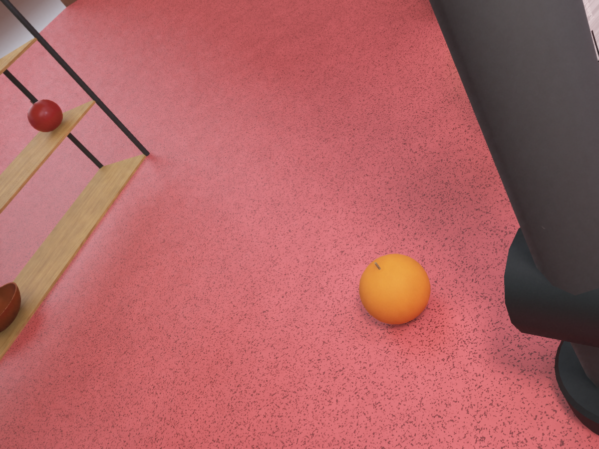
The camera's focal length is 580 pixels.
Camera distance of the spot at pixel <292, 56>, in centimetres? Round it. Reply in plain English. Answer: The spot at pixel <292, 56> sits about 137 cm away.
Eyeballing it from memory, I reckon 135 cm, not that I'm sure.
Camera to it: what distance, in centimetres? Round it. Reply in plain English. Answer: Somewhere near 137 cm.
